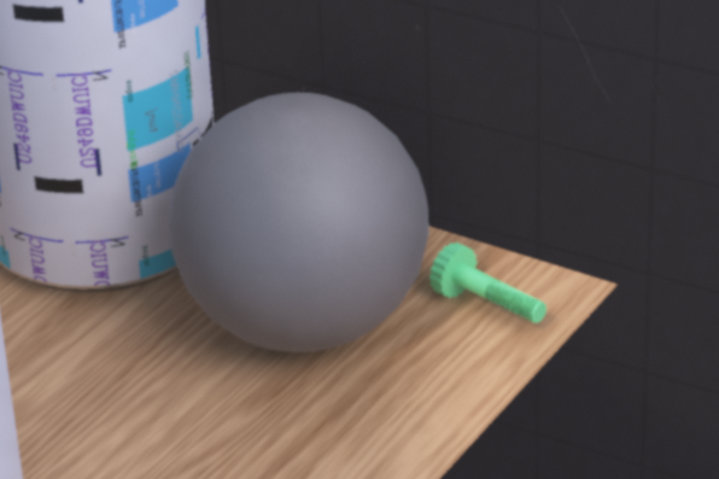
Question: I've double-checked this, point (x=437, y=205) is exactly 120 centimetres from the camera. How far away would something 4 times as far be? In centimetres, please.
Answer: 480 cm

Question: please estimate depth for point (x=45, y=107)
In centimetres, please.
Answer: roughly 87.7 cm

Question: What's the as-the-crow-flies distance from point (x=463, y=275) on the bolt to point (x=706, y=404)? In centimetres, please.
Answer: roughly 31 cm

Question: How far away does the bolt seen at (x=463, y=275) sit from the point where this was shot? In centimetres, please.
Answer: roughly 90.4 cm

